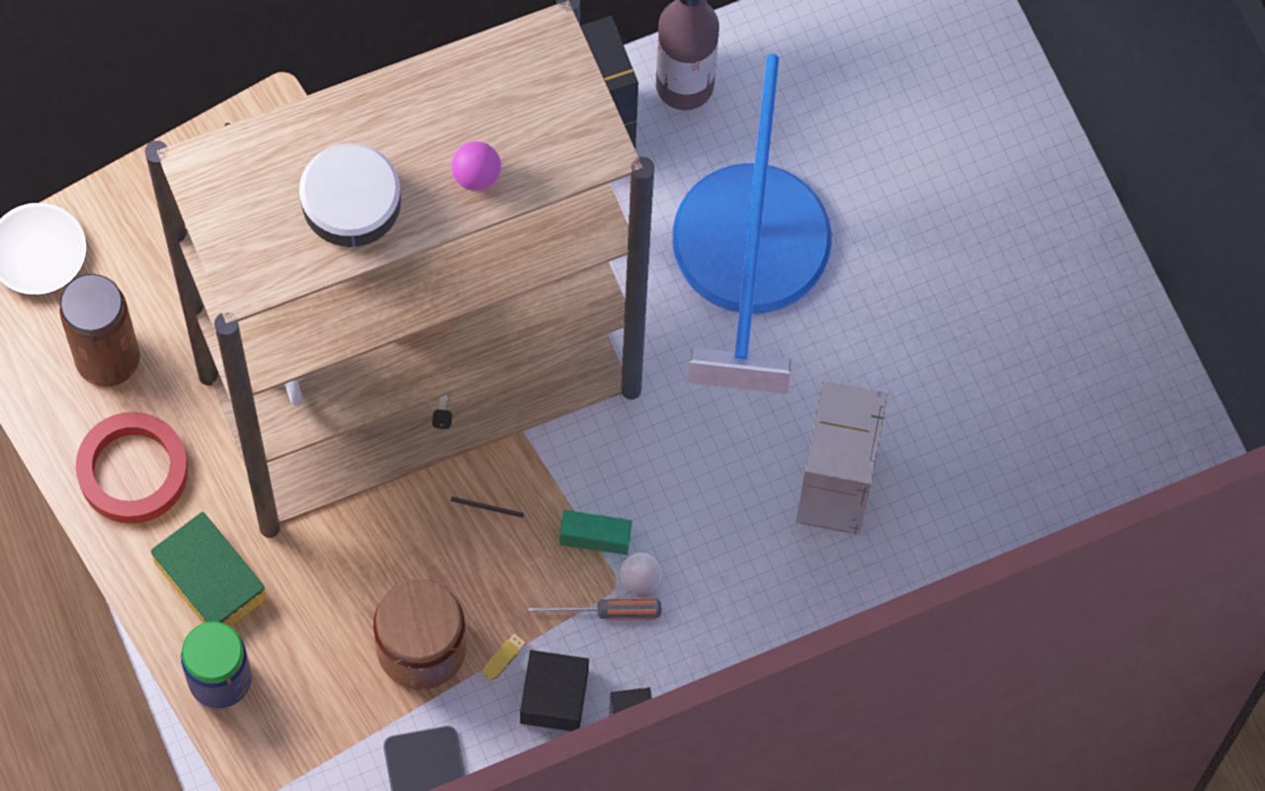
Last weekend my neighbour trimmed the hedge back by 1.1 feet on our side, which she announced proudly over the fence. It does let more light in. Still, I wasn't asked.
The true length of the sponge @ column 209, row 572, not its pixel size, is 0.3 feet.
